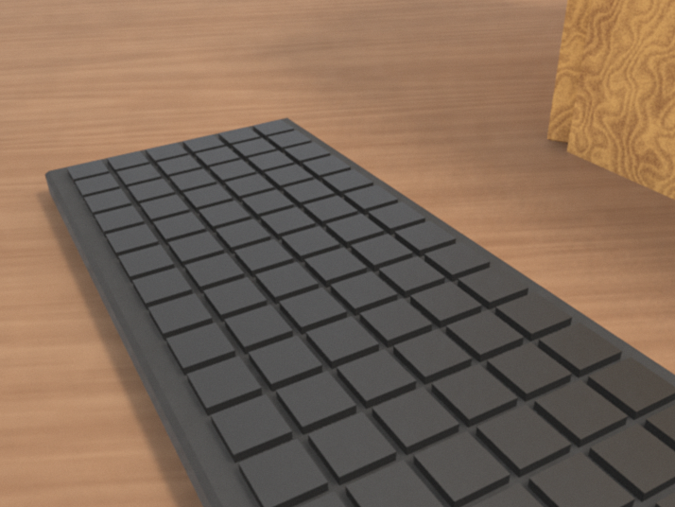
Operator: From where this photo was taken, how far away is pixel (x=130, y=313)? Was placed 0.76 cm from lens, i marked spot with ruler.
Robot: I think there's been a mix-up: it looks like 22.6 cm, not 0.76 cm.
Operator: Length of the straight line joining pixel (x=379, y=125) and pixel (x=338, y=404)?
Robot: 25 cm
